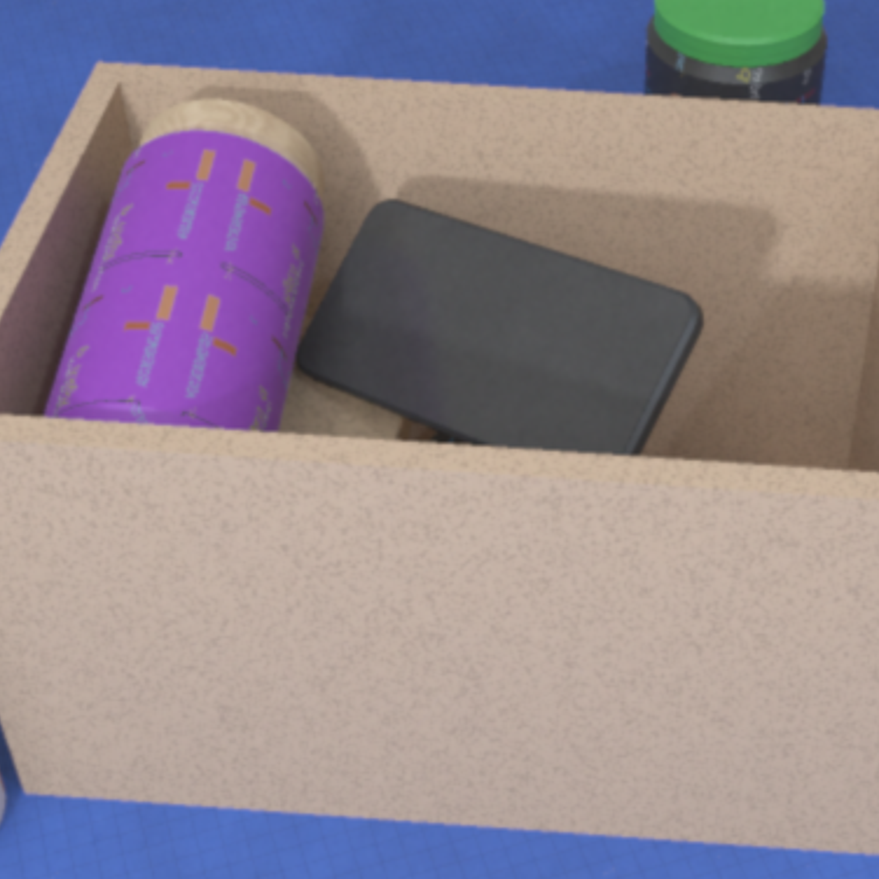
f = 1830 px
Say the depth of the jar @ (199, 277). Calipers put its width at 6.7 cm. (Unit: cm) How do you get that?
Real size = 6.7 cm (as stated)
Endpoints: (98, 250), (308, 297)
Size in the image = sqrt((308 - 98)**2 + (297 - 250)**2) = 215 px
Distance from the camera = focal length * real size / size in the image = 1830 * 6.7 / 215 = 57.0 cm
